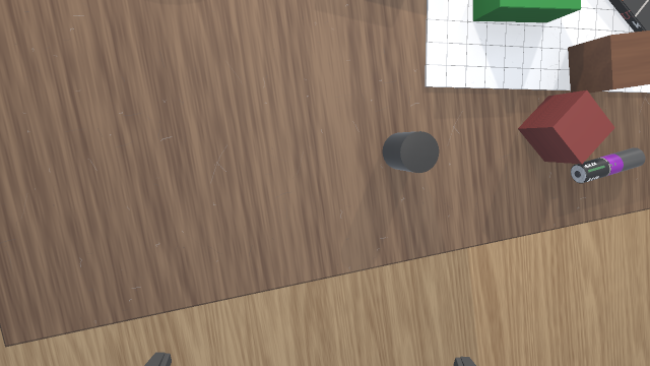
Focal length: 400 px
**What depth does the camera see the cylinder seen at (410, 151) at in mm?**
303 mm.

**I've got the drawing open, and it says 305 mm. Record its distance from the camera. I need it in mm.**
305 mm.

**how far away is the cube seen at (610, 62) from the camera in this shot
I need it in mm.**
326 mm.

